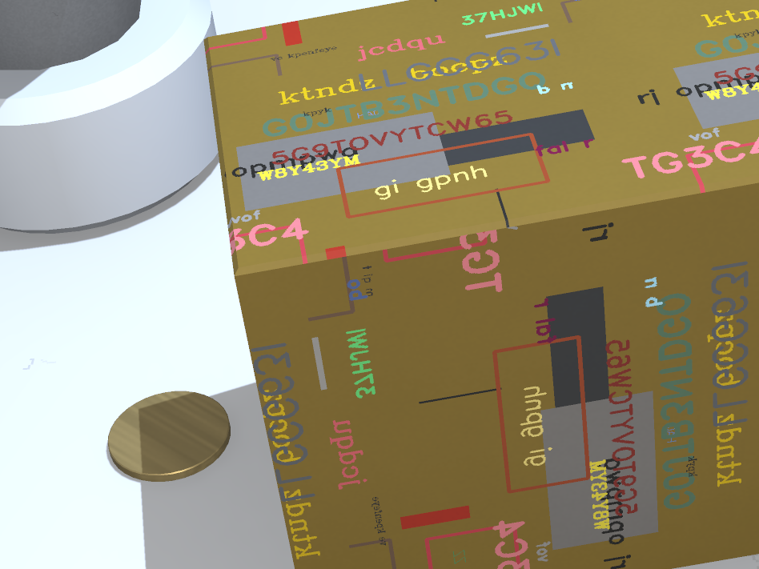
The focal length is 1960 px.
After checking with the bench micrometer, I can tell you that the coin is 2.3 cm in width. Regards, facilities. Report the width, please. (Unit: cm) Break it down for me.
Actual size ≈ 2.3 cm, as given
There's nothing to calculate: the width is 2.3 cm.
